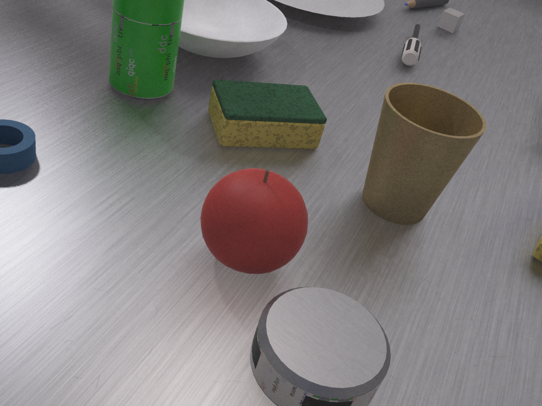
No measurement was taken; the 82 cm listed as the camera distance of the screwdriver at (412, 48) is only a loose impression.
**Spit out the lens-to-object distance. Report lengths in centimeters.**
80.6

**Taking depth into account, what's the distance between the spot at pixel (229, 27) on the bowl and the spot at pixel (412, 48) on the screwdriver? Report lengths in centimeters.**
25

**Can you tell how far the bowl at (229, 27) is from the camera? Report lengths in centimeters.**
77.4

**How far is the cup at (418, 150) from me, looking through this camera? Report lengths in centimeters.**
47

